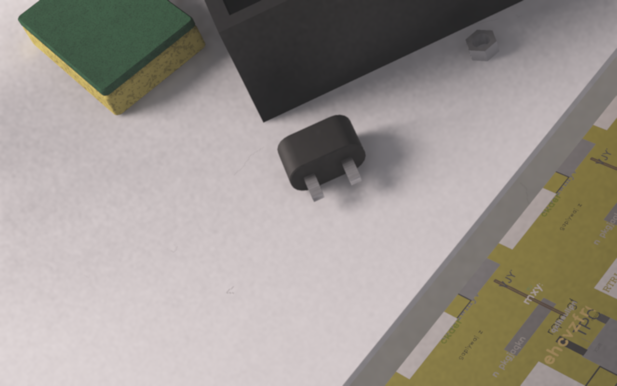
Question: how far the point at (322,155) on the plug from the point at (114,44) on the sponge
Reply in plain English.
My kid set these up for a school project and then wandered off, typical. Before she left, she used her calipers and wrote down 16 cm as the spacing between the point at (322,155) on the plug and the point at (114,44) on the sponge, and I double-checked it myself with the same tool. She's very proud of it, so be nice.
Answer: The stated value is 16 cm.

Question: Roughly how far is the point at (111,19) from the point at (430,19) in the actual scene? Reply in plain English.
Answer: It comes to 18.6 cm.

